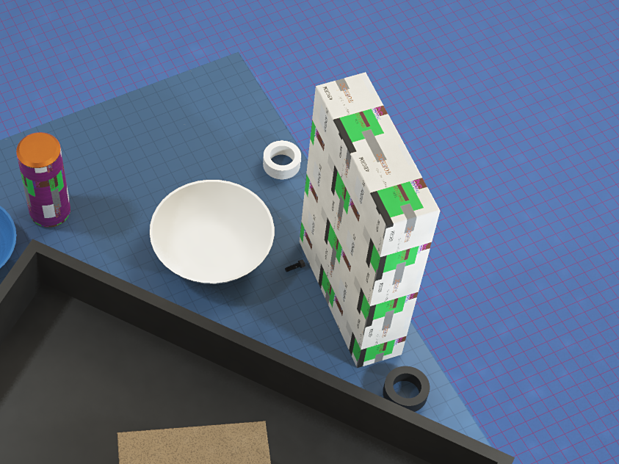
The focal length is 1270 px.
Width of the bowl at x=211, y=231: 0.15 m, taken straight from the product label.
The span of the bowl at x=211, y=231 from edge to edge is 0.15 m.
